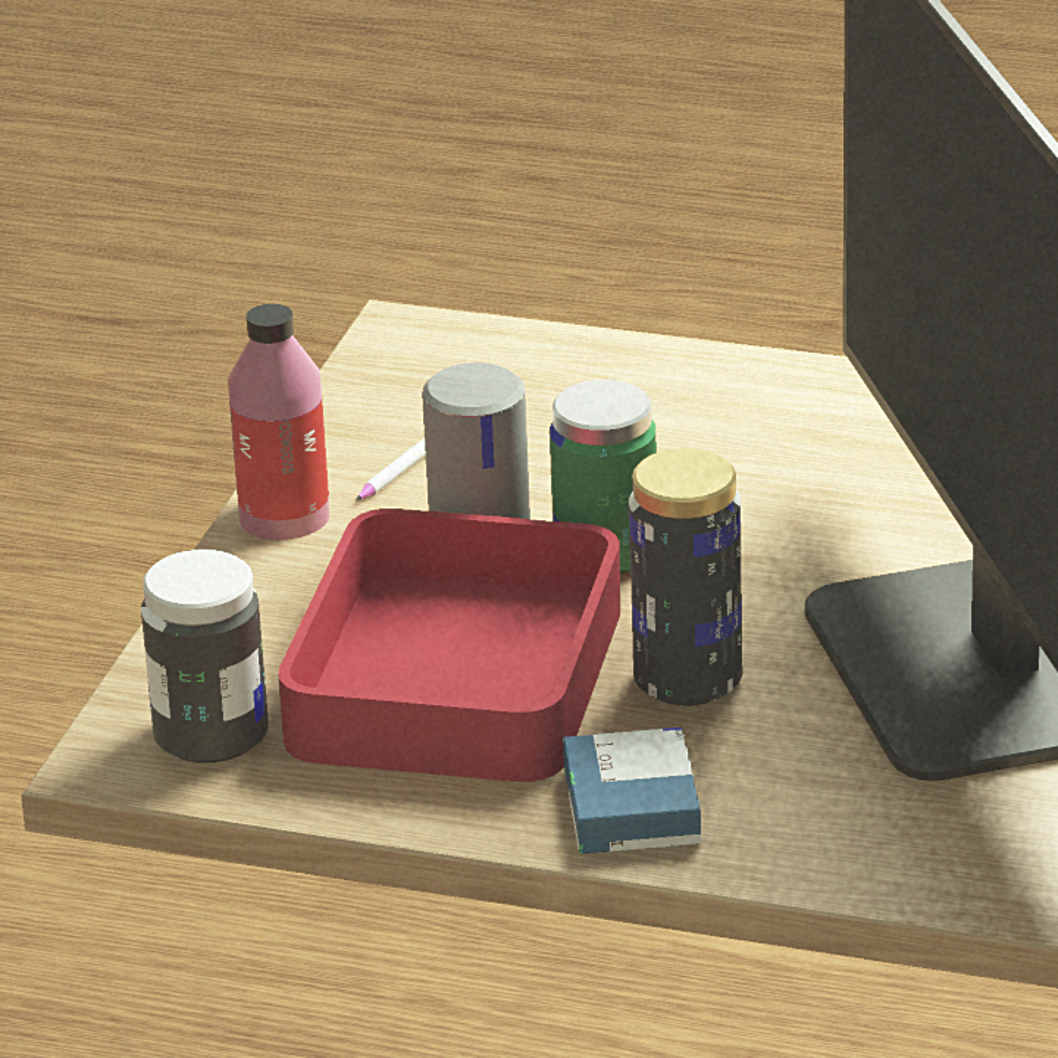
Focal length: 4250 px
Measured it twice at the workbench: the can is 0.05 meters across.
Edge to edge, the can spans 0.05 meters.
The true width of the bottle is 0.05 meters.
